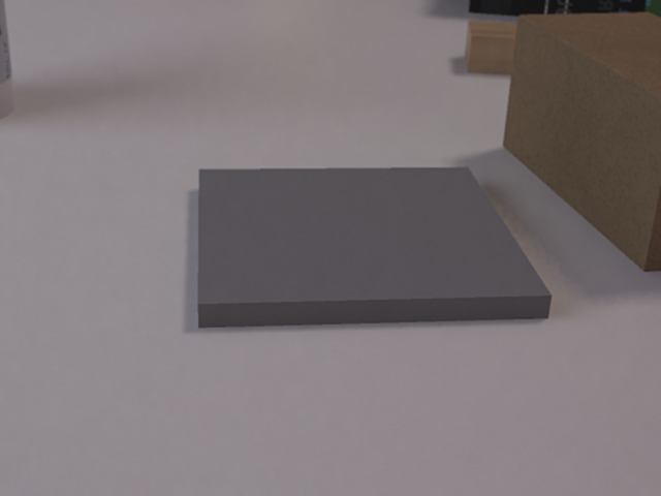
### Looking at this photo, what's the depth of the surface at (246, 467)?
22.3 cm

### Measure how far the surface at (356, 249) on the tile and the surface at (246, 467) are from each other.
10.1 cm

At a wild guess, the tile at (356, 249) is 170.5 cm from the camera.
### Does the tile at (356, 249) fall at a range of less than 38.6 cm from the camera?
Yes

